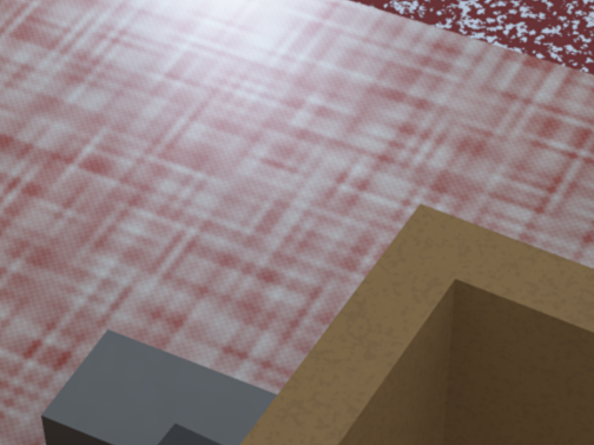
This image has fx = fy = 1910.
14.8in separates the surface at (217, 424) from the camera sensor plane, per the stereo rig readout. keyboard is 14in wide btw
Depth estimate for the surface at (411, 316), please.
The camera is 9.1in from the surface at (411, 316).
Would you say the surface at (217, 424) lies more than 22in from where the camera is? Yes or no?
no
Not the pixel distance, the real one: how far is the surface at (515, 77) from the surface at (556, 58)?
It comes to 40.1in.
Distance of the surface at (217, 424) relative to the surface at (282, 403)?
Straight line: 6.1in.
